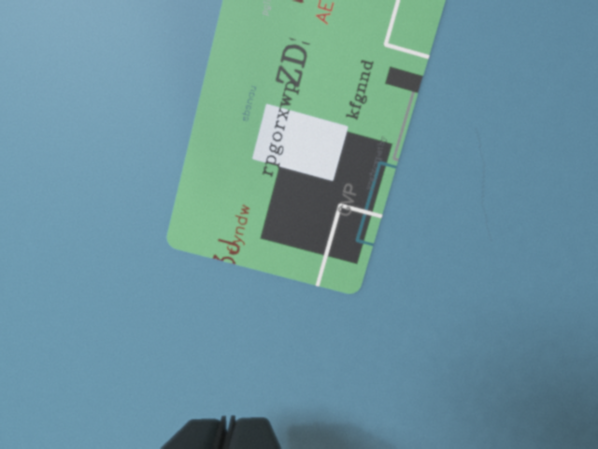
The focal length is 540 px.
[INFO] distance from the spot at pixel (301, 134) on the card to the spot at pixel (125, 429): 10 centimetres.
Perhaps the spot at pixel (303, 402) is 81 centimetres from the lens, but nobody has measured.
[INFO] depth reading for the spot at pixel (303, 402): 15 centimetres.
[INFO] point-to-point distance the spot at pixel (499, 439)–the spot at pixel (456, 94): 10 centimetres.
